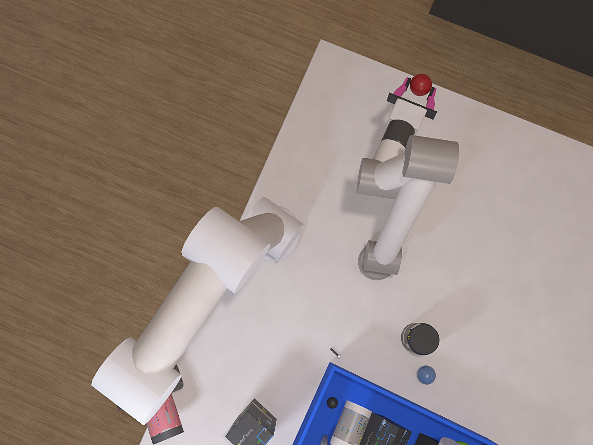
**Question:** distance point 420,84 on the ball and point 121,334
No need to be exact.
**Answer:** 60 in

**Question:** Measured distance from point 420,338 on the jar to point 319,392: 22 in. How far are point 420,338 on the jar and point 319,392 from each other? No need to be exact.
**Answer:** 22 in

